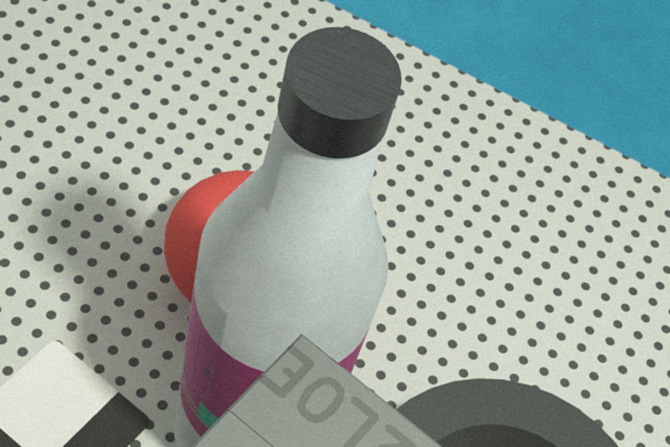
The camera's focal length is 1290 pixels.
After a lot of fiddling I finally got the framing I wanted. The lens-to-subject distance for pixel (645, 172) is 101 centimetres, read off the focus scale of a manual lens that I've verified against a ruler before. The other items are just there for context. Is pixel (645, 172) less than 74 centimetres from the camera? No
